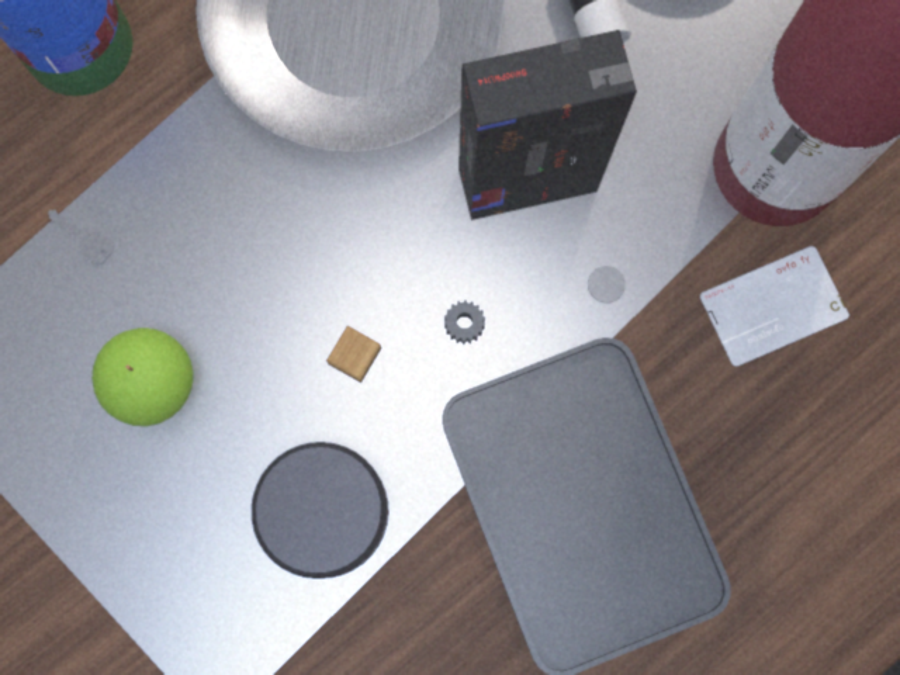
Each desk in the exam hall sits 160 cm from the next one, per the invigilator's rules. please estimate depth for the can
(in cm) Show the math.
Physical size: about 8.5 cm
Edges: (251, 510), (388, 510)
Apparent size = 388 - 251 = 137 px
Focal length: about 1230 px
Depth = focal length * physical size / apparent size = 1230 * 8.5 / 137 = 76.3 cm
